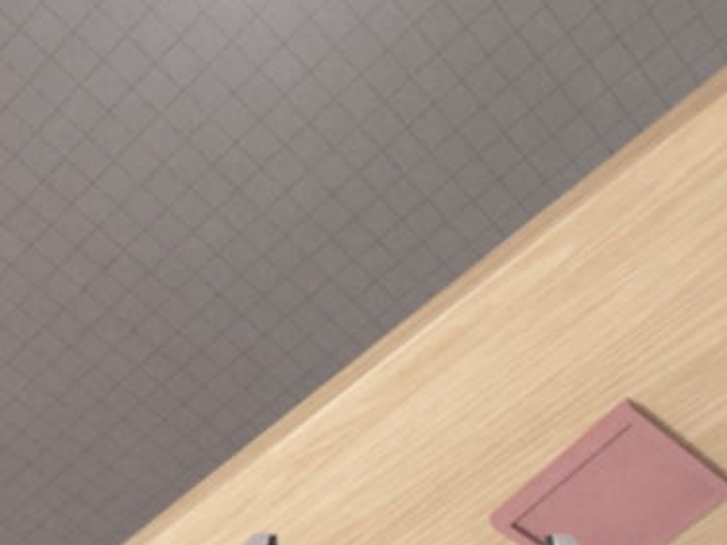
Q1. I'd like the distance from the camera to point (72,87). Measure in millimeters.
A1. 1127

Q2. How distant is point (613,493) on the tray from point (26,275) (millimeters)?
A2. 1047

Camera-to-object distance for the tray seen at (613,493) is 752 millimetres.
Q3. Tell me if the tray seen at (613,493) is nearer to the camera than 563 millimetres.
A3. no

